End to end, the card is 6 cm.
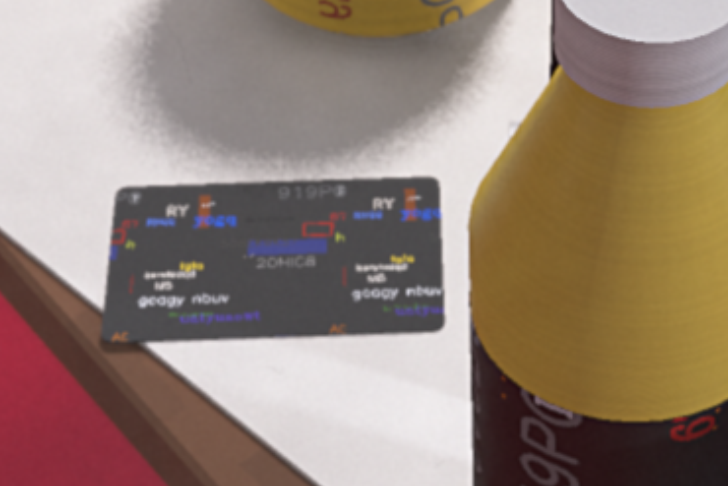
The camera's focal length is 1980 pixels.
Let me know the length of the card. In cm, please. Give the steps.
Physical span ≈ 6.0 cm (your figure)
No estimate is needed, so the answer is 6.0 cm.
